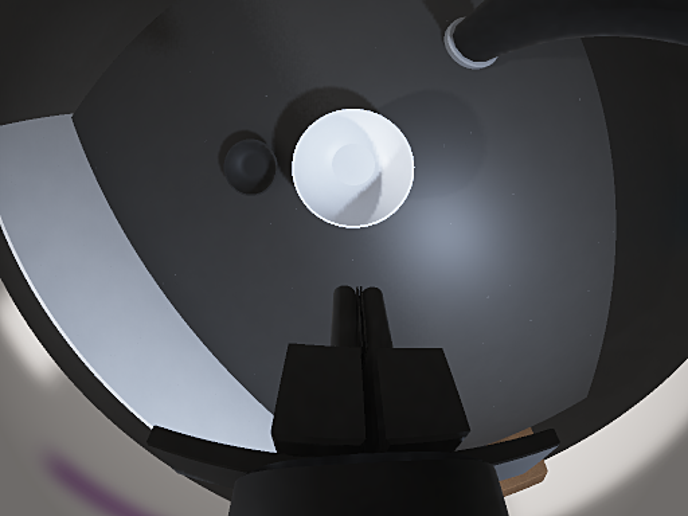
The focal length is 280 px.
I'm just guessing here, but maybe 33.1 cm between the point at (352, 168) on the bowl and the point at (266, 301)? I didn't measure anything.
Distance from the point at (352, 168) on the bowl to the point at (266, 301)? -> 31.1 cm
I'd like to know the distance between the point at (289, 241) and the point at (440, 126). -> 32 cm
